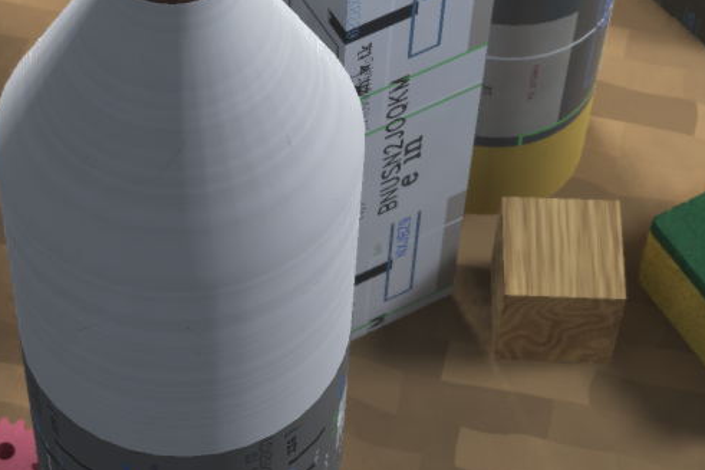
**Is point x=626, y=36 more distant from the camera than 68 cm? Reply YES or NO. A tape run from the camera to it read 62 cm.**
NO

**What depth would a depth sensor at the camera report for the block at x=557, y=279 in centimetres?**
54 cm

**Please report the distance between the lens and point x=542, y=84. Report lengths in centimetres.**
54 cm

